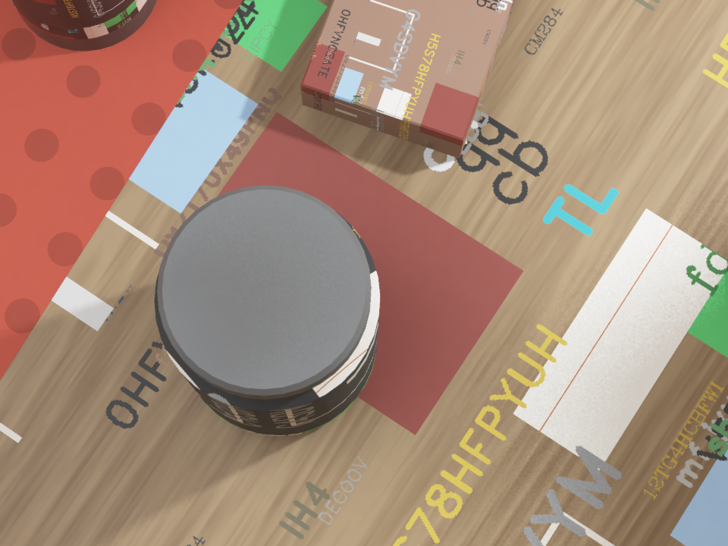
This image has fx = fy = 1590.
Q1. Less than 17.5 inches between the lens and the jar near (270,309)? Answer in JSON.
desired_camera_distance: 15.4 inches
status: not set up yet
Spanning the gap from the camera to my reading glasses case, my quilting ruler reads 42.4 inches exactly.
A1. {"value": false}

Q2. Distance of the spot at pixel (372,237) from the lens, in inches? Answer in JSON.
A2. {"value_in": 26.7}

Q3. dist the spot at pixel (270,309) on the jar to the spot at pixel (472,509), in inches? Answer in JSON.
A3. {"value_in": 6.1}

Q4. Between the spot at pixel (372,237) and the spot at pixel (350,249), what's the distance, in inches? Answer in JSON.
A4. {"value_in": 4.8}

